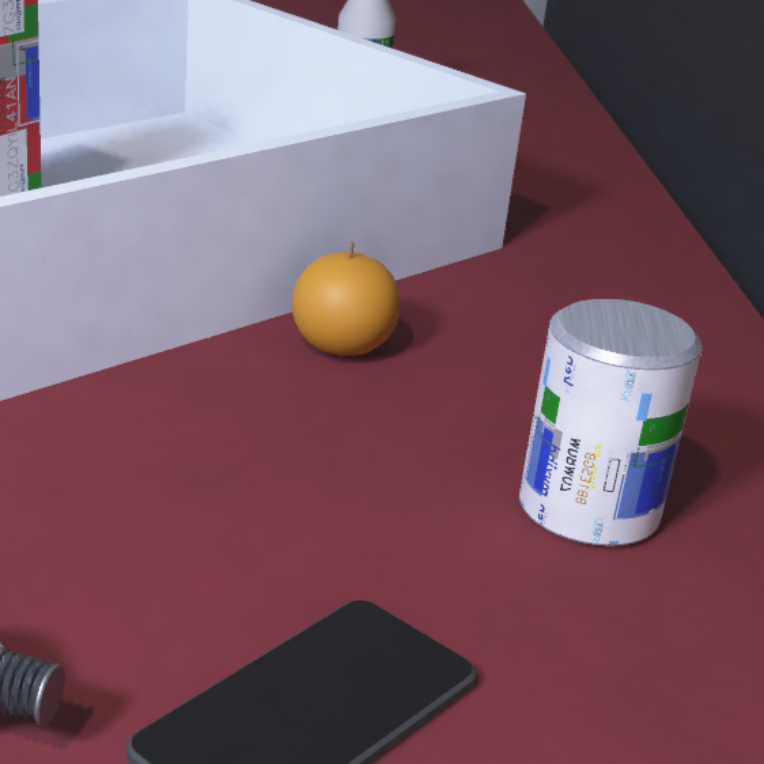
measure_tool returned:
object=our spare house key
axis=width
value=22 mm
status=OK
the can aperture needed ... 71 mm
